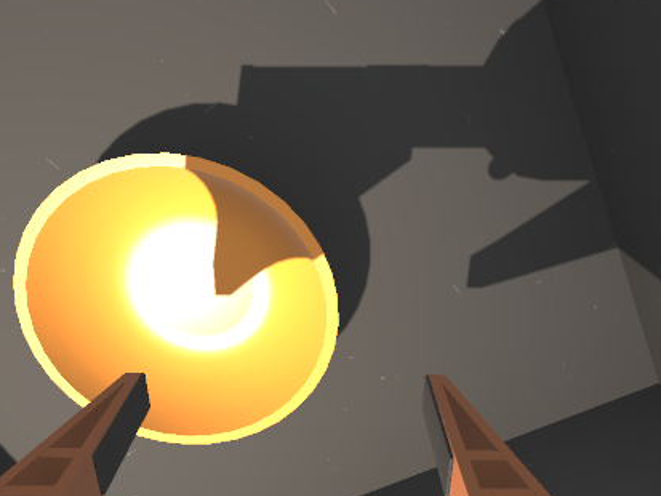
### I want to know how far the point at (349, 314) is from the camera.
15.4 cm

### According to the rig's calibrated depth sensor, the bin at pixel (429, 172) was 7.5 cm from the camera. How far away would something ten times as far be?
75 cm

